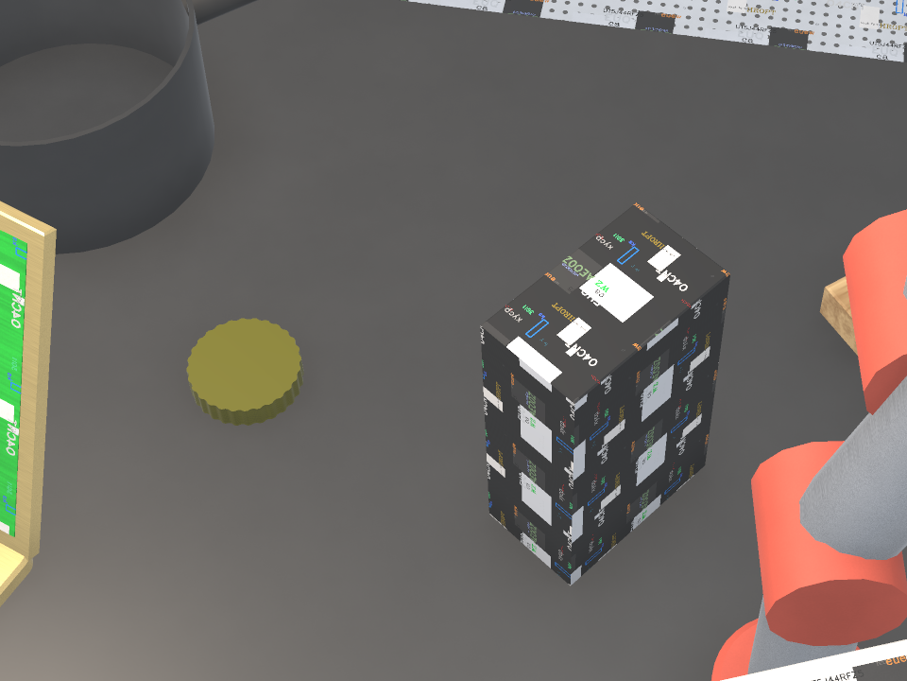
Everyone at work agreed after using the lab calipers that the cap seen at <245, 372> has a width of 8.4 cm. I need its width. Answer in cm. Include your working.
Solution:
True size ≈ 8.4 cm, as given
No estimate is needed, so the answer is 8.4 cm.
